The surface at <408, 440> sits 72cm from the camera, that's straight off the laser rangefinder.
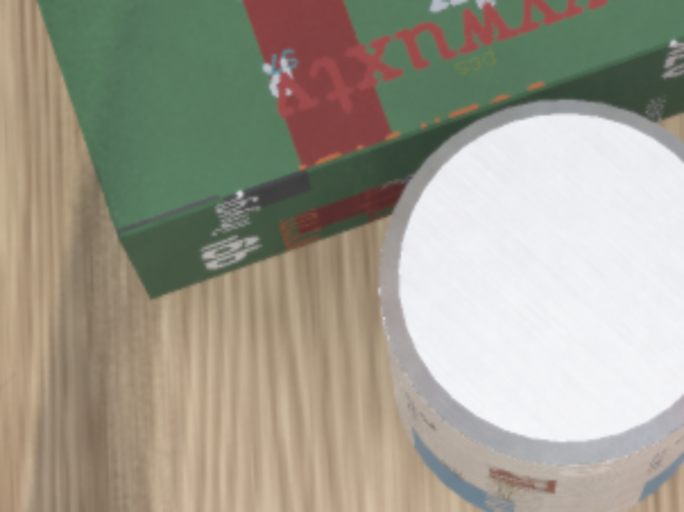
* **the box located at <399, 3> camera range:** 66.9cm
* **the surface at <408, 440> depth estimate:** 72cm
